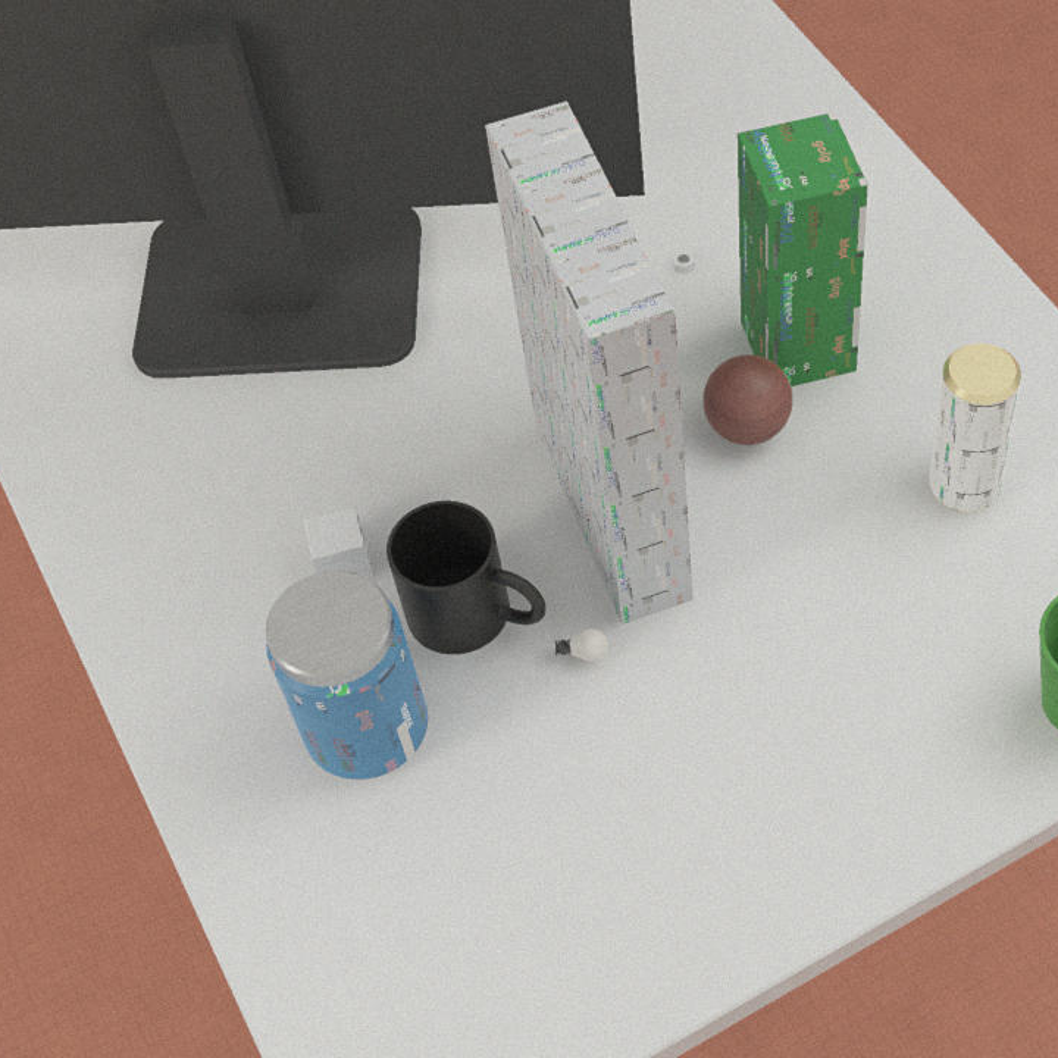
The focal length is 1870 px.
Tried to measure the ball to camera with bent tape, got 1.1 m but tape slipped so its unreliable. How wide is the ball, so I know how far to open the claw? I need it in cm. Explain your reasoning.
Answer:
Distance from the camera ≈ 135.8 cm
Endpoints: (716, 431), (779, 367)
Apparent size = √((779 − 716)² + (431 − 367)²) = 90 px
Actual size = distance from the camera × apparent size / focal length = 135.8 × 90 / 1870 = 6.5 cm
